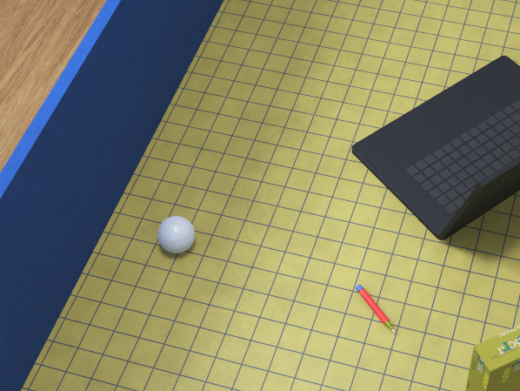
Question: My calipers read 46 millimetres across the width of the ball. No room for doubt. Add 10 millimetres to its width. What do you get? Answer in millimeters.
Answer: 56 millimetres

